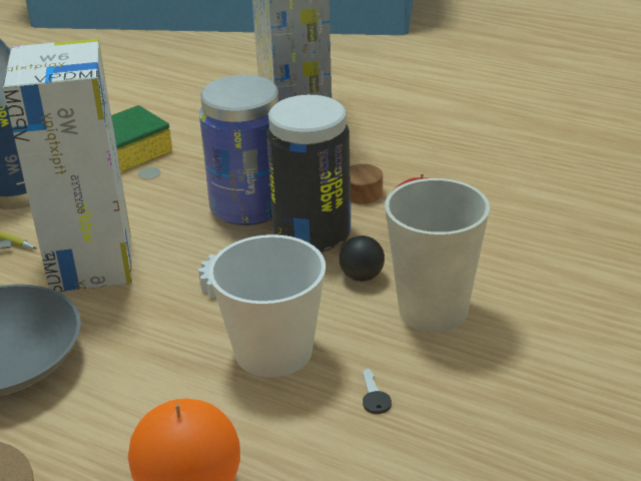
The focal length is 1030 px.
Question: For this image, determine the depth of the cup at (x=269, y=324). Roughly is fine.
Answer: About 76cm

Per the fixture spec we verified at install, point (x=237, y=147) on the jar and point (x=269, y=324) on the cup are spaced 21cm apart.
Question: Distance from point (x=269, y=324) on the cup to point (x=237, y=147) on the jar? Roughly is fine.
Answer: 21cm

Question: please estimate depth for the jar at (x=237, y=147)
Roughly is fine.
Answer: About 87cm

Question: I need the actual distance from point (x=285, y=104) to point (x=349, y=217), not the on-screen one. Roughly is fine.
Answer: About 11cm

